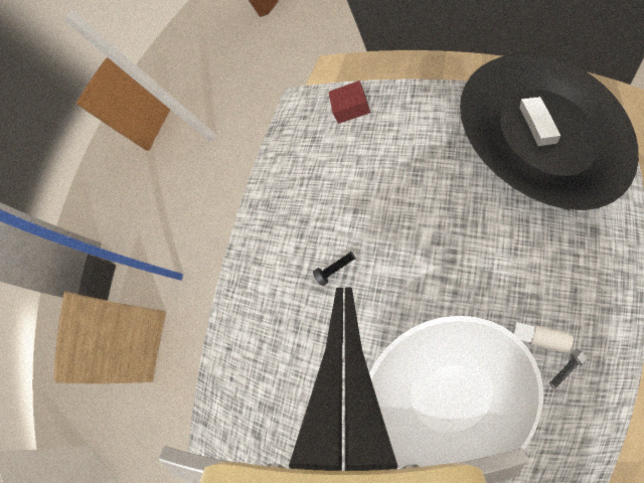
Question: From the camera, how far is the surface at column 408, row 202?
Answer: 9.4 inches.

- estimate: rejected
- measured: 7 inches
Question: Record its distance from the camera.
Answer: 7 inches.

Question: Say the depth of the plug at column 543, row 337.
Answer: 4.6 inches.

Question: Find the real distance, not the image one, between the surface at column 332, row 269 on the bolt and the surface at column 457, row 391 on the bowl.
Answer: 4 inches.

